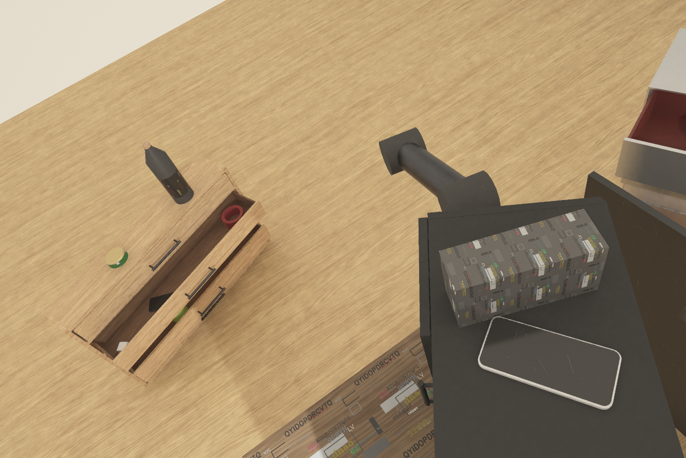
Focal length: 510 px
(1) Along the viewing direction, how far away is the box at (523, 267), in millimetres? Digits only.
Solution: 586
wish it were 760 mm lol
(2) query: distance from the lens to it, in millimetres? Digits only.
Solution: 586
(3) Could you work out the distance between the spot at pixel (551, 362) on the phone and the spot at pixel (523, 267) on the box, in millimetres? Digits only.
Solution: 120
